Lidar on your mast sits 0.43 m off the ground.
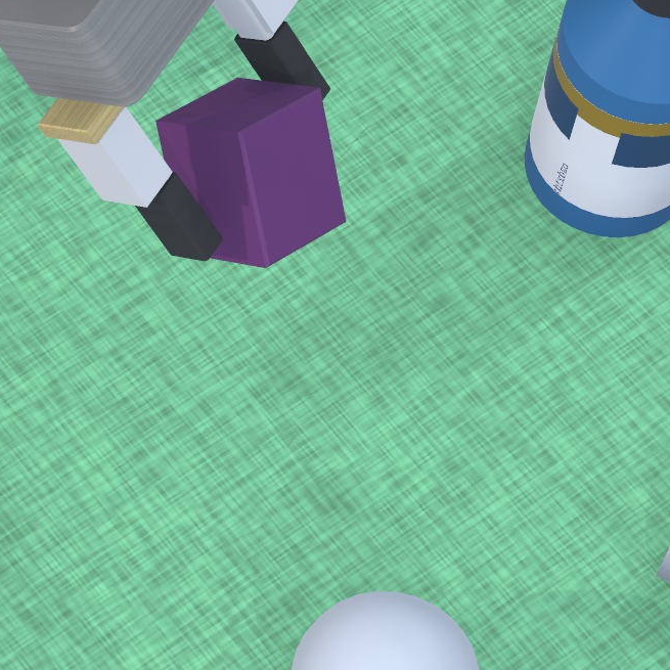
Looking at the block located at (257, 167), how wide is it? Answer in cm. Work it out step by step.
Distance from the camera ≈ 106.6 cm
Edge pixels: (195, 198), (329, 136)
Size in pixels = √((329 − 195)² + (198 − 136)²) = 148 px
Focal length ≈ 3510 px
True size = distance from the camera × size in pixels ÷ focal length = 106.6 × 148 ÷ 3510 = 4.5 cm
